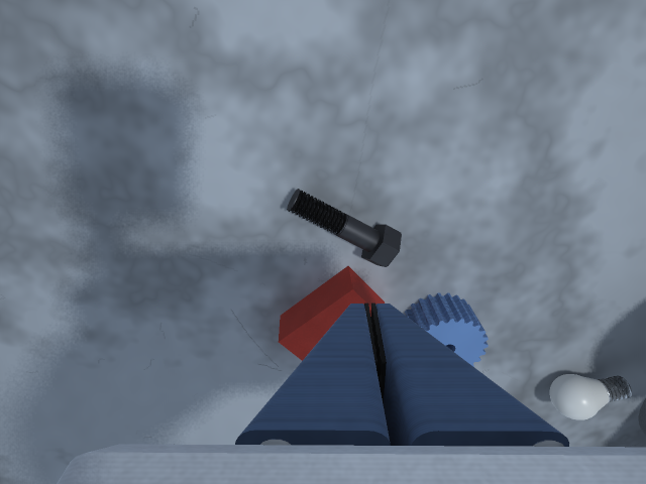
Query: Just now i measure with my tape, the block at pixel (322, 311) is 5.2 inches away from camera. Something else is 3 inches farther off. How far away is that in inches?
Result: 8.2 inches
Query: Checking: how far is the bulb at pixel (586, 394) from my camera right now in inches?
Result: 6.3 inches
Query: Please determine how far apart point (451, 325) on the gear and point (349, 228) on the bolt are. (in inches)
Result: 2 inches
